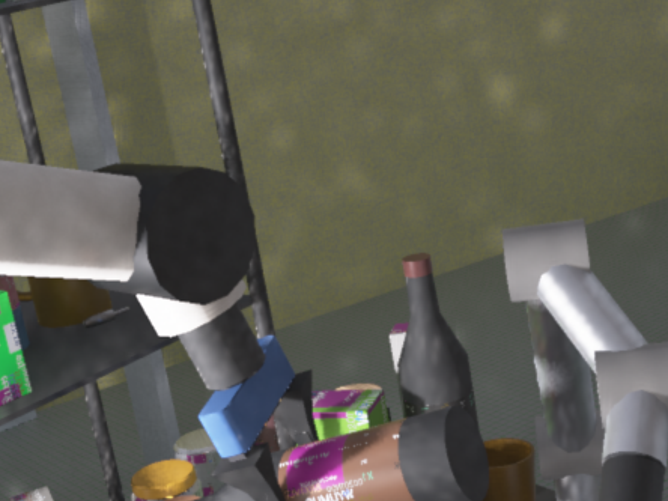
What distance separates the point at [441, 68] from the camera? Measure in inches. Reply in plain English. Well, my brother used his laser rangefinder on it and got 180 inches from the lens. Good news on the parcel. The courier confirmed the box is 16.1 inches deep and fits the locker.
It's 180 inches away.
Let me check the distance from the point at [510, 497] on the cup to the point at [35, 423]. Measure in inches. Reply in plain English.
I get 113.1 inches.
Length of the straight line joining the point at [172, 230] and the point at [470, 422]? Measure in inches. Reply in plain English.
I get 10.6 inches.
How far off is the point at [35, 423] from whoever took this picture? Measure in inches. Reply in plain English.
154.3 inches.
